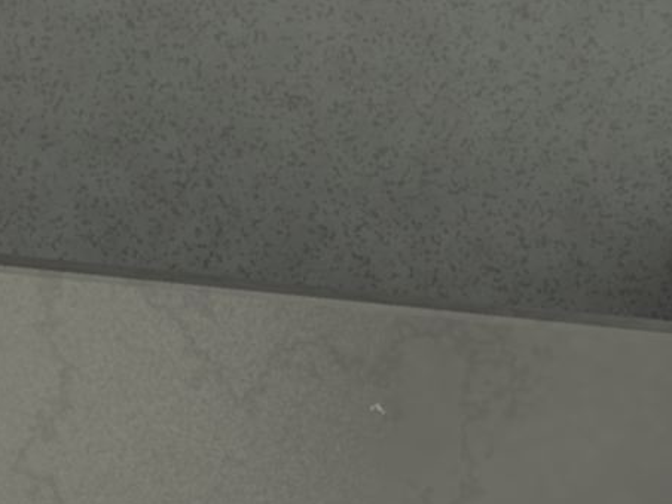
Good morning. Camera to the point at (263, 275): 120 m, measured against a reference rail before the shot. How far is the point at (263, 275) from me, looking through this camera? It looks closer to 119.6 cm, so I'd double-check that 120 m.
